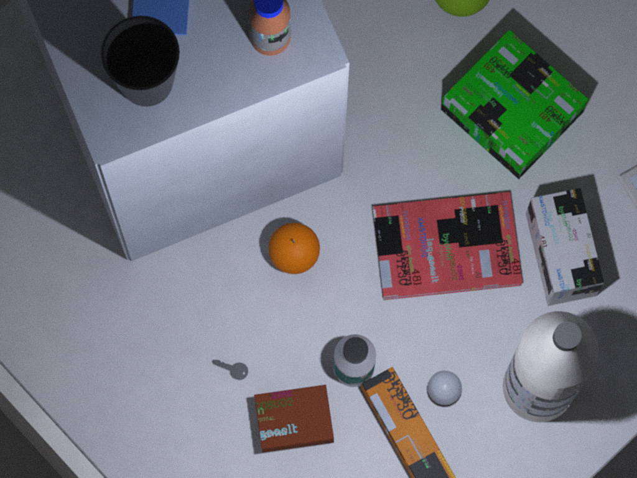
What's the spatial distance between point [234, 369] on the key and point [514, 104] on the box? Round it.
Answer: 0.5 metres
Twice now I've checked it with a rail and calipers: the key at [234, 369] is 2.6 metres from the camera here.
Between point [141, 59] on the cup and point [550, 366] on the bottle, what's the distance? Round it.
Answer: 0.5 metres
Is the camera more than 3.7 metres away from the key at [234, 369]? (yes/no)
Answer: no
